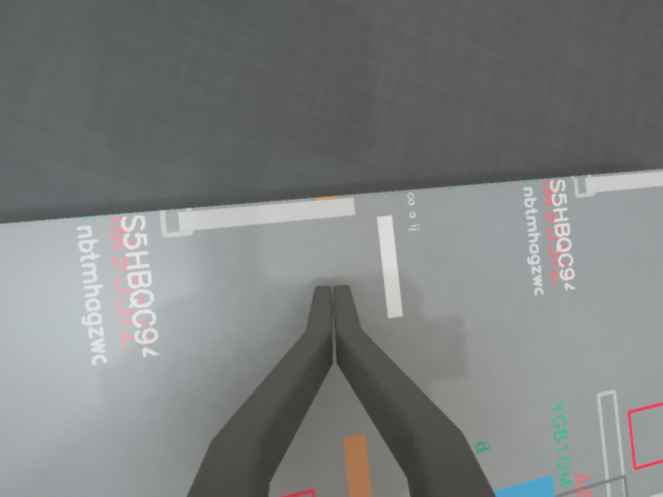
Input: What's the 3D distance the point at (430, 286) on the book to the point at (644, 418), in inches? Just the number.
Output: 3.7
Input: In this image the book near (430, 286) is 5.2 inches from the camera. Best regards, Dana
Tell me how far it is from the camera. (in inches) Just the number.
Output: 5.2
